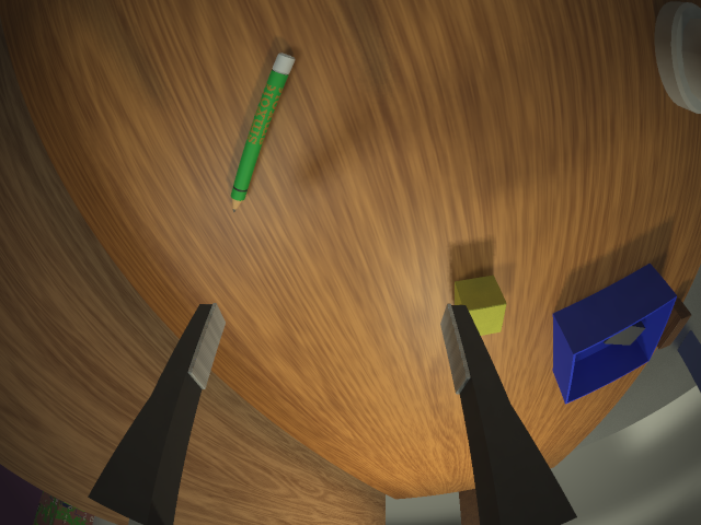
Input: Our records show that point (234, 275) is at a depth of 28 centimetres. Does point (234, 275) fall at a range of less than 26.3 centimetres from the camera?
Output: no
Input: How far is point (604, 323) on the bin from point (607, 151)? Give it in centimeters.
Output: 18.7
